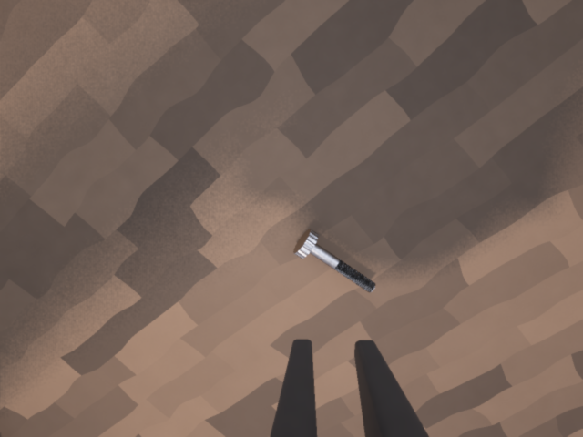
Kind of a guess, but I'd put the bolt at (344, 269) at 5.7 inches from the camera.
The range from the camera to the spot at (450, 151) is 5.6 inches.
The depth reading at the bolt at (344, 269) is 6.1 inches.
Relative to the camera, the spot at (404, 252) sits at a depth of 6.3 inches.
